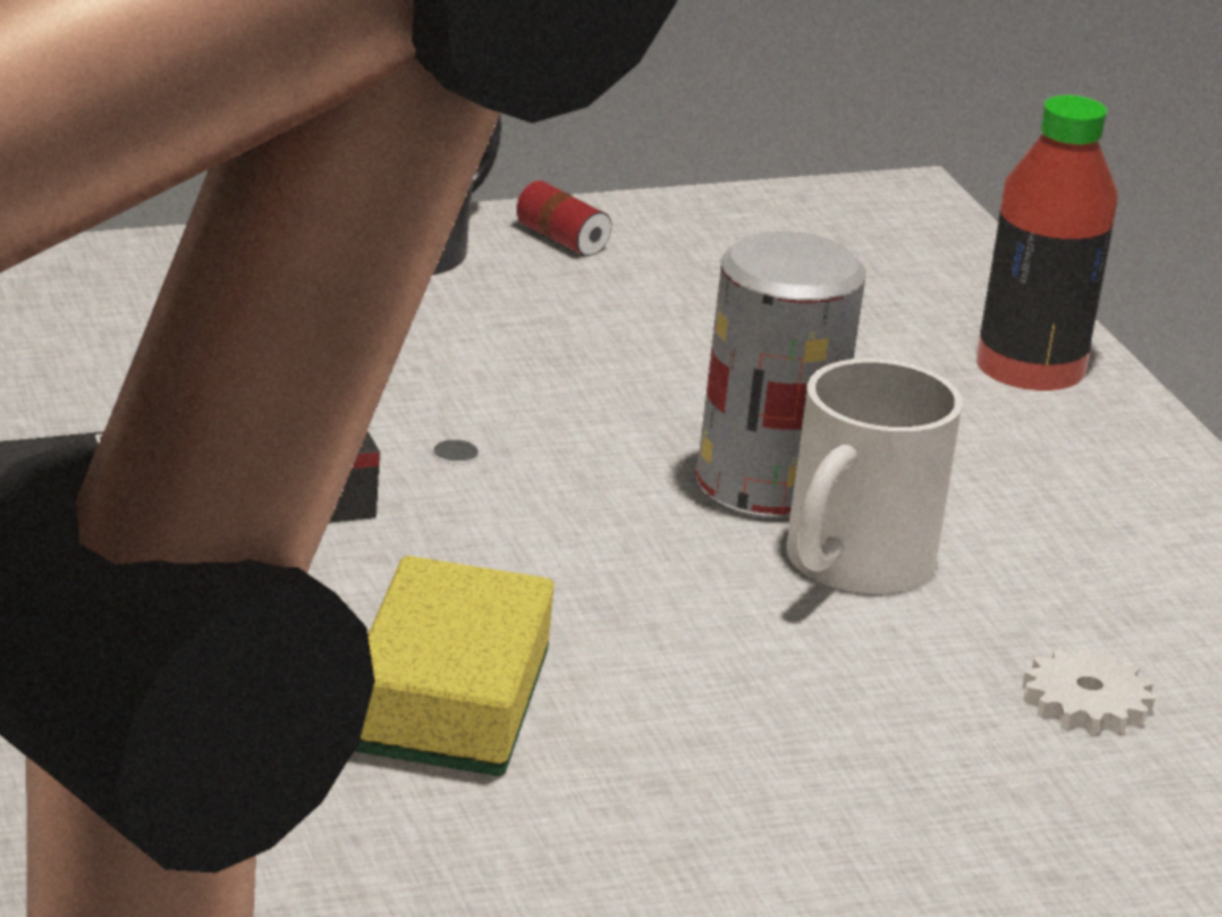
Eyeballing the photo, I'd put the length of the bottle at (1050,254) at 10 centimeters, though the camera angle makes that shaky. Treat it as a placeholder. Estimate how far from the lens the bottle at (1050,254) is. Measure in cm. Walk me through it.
True size ≈ 14.9 cm
Endpoints: (1026, 388), (1077, 97)
Size in the image = √((1077 − 1026)² + (388 − 97)²) = 295 px
Focal length ≈ 3250 px
Distance = focal length × true size / size in the image = 3250 × 14.9 / 295 = 164.2 cm
